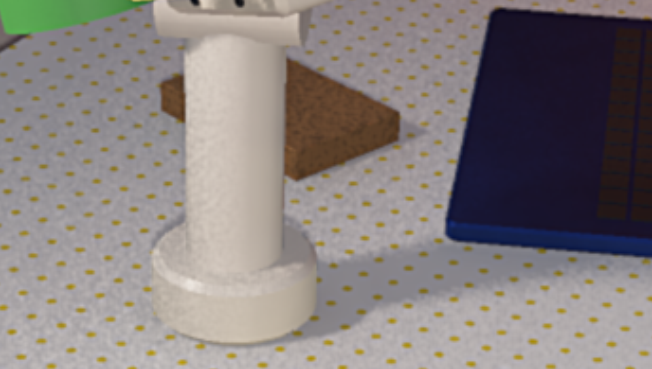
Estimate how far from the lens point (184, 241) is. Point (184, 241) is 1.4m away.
That's 1.4m.
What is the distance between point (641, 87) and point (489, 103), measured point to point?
0.1m
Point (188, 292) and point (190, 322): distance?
0.02m
